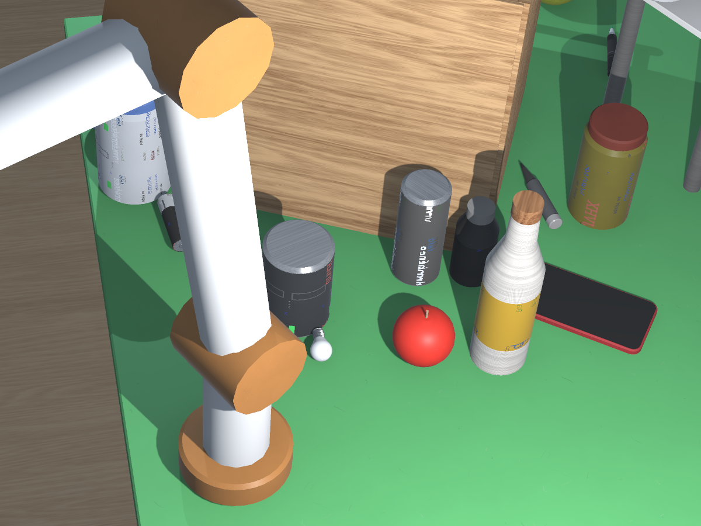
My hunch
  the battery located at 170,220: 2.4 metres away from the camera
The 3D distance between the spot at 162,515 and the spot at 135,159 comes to 0.41 metres.
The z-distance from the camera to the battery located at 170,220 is 1.89 metres.
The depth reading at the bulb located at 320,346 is 1.78 metres.
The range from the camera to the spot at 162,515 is 1.66 metres.
